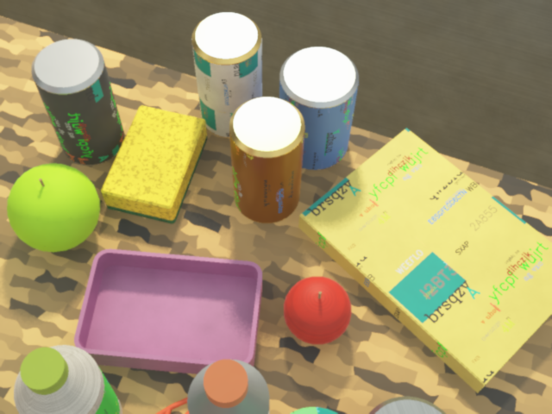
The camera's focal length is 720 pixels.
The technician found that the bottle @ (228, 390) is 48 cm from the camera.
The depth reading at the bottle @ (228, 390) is 48 cm.
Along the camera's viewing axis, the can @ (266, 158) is 61 cm out.
